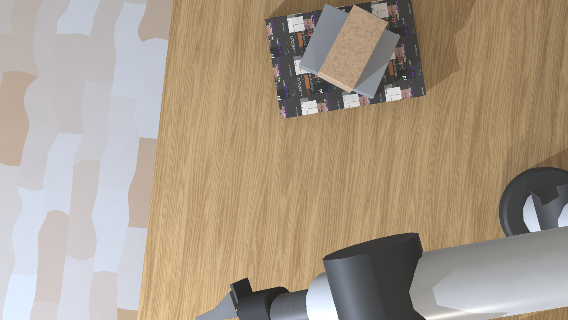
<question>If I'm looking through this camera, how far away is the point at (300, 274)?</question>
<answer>Roughly 1.362 metres.</answer>
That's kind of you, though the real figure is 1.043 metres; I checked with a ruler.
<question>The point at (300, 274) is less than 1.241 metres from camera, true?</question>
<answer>Yes.</answer>
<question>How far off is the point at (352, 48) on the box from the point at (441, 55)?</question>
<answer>Roughly 0.141 metres.</answer>
